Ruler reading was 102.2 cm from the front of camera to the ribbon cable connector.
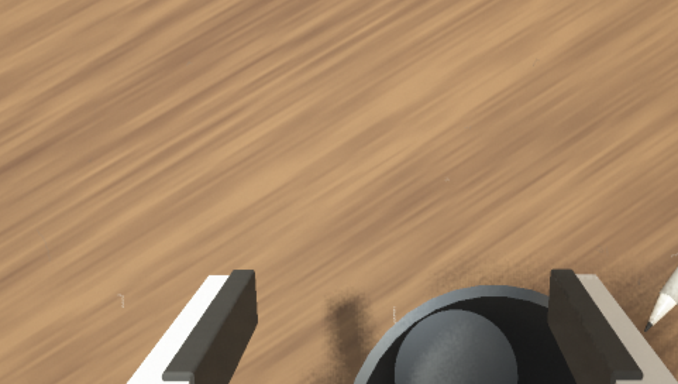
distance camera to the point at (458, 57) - 24.9 cm
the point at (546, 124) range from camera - 24.3 cm
